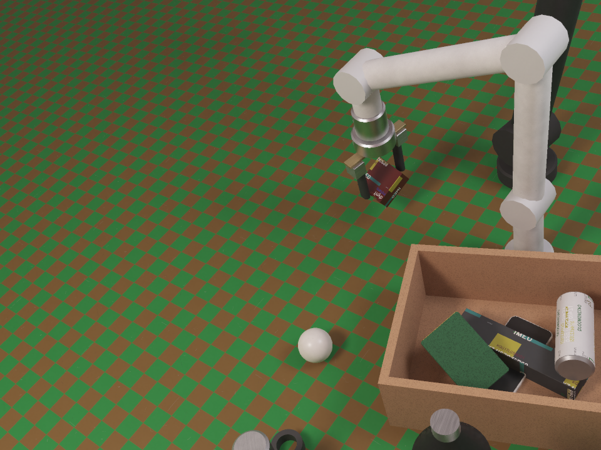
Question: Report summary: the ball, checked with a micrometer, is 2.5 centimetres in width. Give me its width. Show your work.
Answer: Physical size ≈ 2.5 cm (as stated)
No estimate is needed, so the answer is 2.5 cm.
